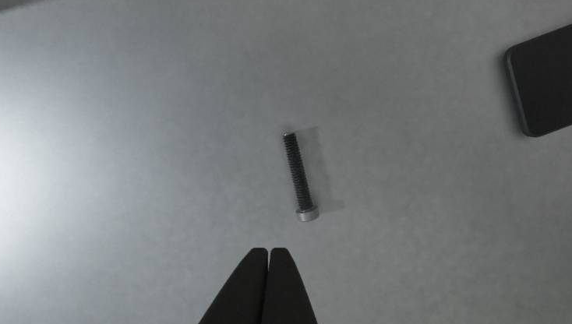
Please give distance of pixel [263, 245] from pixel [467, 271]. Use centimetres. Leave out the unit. 18.2
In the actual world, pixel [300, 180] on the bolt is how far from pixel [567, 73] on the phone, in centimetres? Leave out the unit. 22.9
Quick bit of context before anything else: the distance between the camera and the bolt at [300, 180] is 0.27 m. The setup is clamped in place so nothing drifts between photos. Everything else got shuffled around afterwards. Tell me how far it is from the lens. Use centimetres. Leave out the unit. 27
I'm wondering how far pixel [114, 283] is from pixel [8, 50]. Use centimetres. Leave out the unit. 20
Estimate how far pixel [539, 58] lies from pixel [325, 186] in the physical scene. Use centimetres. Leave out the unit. 19.6
